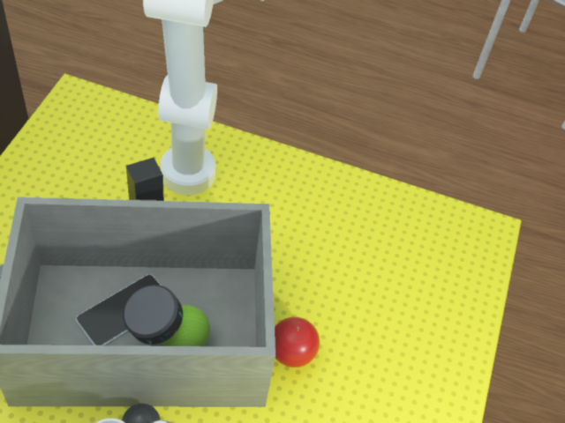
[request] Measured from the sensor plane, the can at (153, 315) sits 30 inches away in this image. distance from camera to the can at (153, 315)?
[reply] 30 inches
